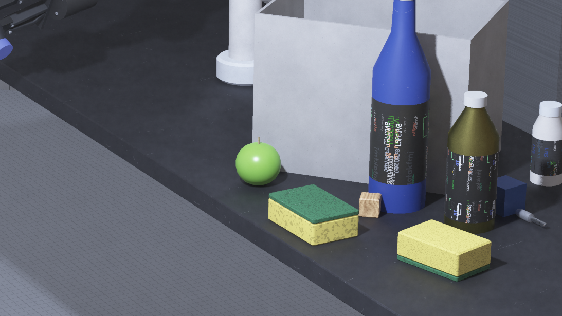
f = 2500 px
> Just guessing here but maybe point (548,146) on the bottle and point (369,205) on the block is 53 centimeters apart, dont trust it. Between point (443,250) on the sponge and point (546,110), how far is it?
approx. 38 centimeters
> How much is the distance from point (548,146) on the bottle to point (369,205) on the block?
approx. 28 centimeters
